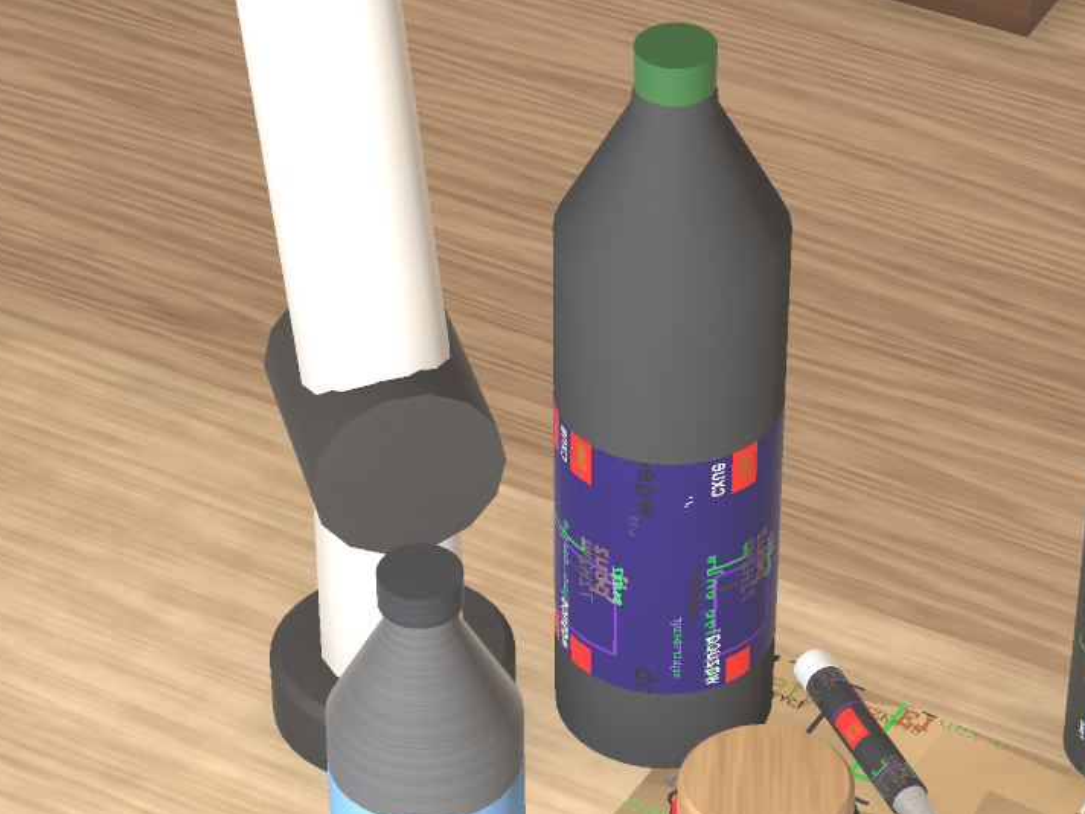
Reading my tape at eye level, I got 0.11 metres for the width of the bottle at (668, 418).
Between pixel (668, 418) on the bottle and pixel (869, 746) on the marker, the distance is 0.23 metres.
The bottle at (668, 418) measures 0.11 metres across.
